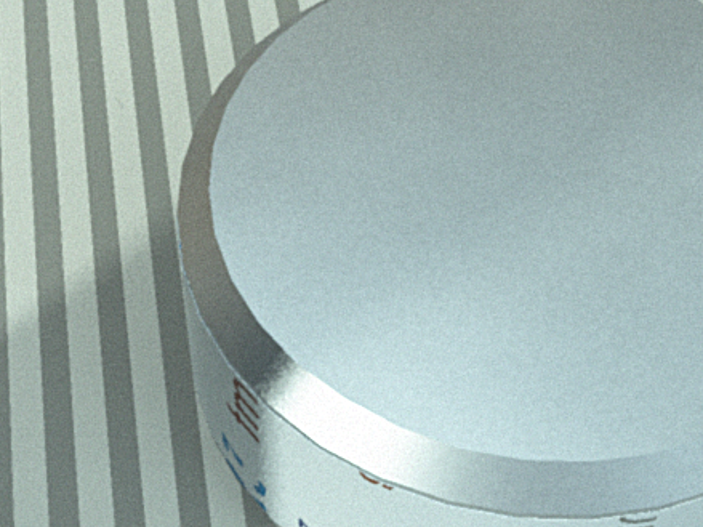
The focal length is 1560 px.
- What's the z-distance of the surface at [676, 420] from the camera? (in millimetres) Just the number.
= 164
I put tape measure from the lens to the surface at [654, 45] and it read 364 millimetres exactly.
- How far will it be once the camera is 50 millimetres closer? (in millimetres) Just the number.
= 314
